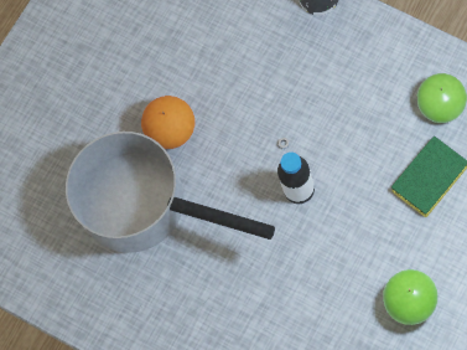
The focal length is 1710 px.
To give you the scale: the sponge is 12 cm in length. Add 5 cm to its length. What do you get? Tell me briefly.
That would be 17 cm.
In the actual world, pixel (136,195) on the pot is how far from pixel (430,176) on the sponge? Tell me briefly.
Straight line: 51 cm.
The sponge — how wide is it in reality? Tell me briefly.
8 cm wide.
